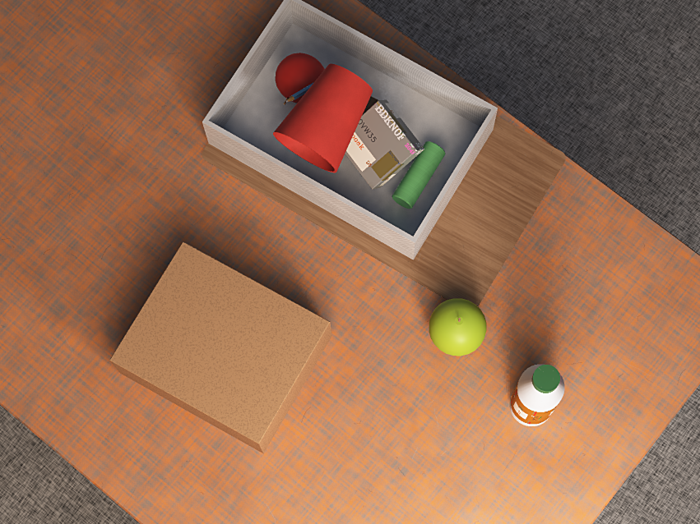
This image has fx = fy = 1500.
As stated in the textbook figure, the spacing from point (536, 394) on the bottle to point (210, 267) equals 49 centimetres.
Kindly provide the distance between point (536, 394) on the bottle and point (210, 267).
Using the given value, 49 centimetres.

